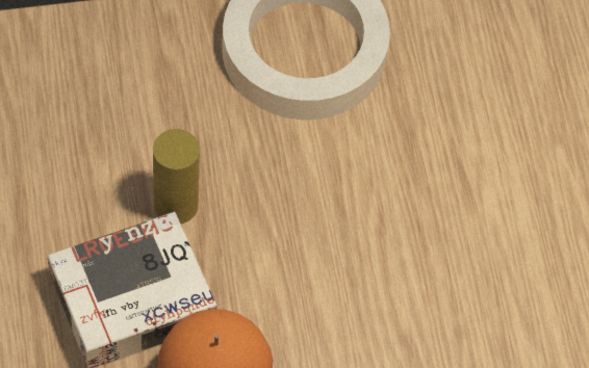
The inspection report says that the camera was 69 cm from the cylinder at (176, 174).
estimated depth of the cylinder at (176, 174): 69 cm.
